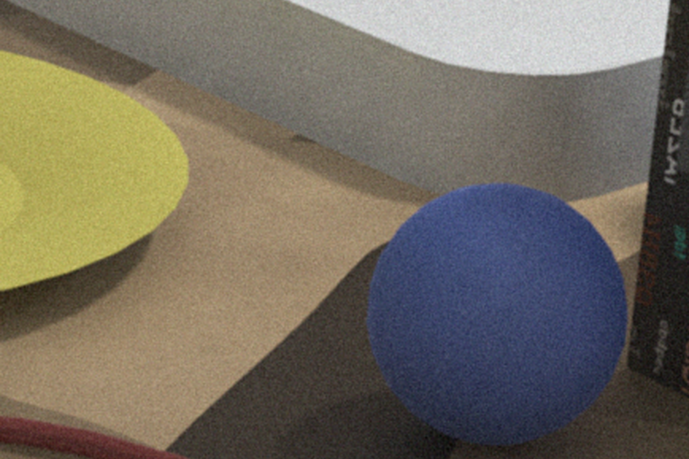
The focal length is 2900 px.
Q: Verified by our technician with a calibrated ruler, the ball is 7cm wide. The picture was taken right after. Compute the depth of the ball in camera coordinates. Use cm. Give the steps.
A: True span = 7.0 cm (given)
Edge pixels: (381, 372), (613, 256)
Apparent span = sqrt((613 - 381)^2 + (372 - 256)^2) = 259 px
Distance = focal length * true span / apparent span = 2900 * 7.0 / 259 = 78.4 cm
